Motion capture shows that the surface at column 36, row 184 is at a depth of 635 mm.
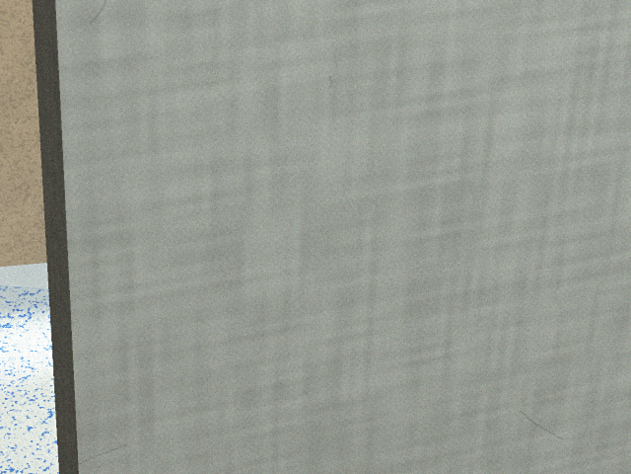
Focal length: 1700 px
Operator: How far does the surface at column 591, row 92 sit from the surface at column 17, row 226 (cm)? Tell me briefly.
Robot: Straight line: 37.2 centimetres.
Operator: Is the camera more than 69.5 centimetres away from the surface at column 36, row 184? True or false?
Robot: false
